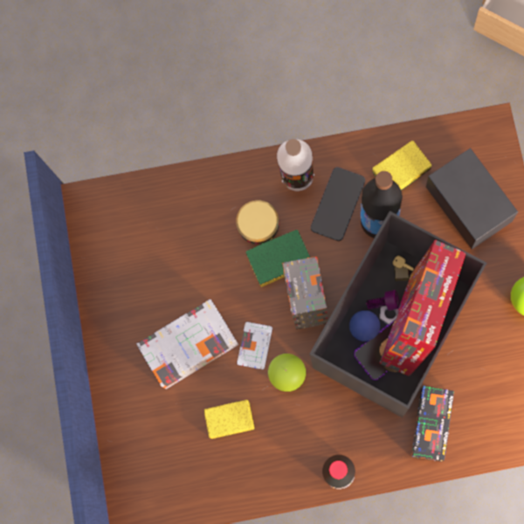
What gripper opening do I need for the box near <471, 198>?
About 11cm.
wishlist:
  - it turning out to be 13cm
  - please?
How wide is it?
Somewhere near 11cm.
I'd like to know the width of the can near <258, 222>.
The can near <258, 222>: about 9cm.
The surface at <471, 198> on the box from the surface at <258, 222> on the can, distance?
The distance is about 43cm.
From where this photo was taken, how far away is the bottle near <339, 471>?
Its depth is about 190cm.
